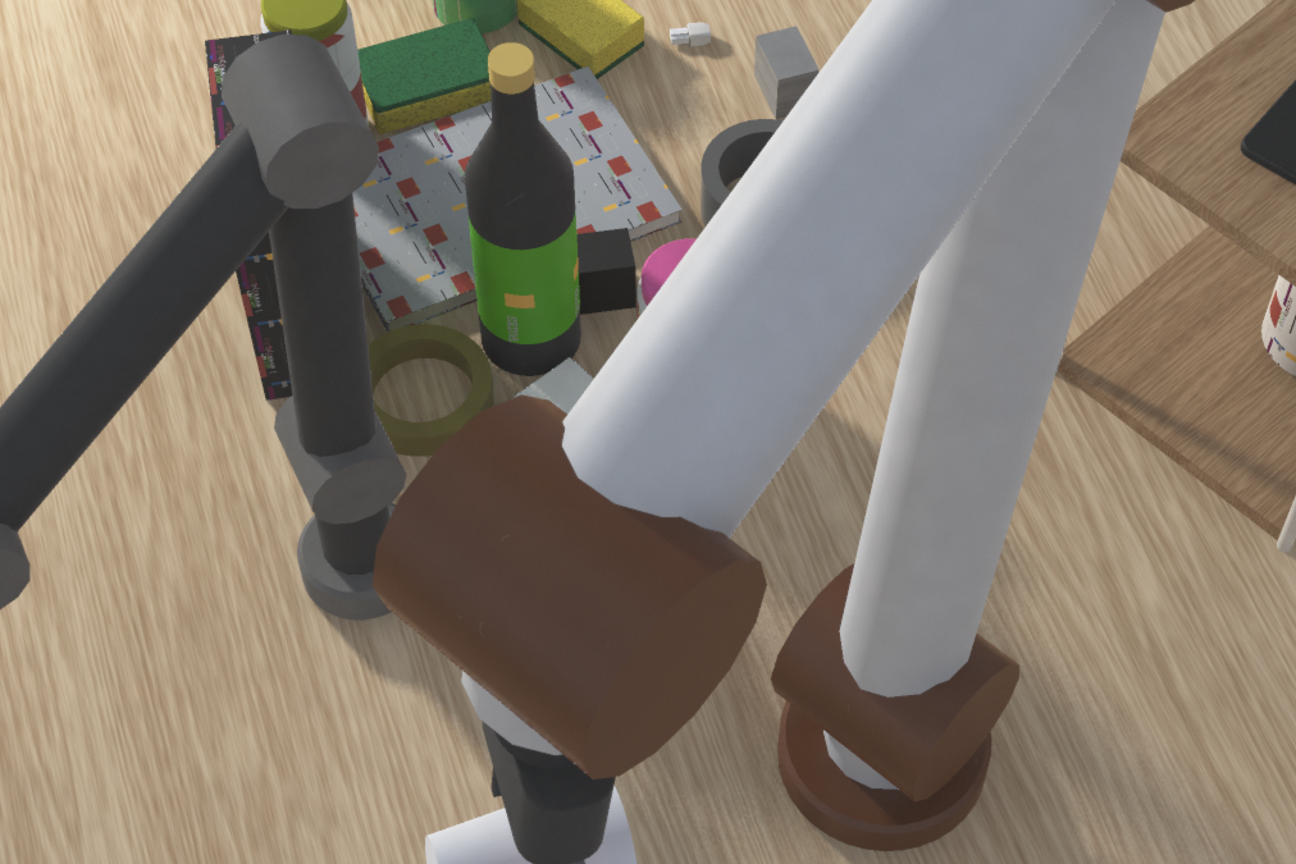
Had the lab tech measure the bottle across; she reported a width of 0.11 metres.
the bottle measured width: 0.11 metres
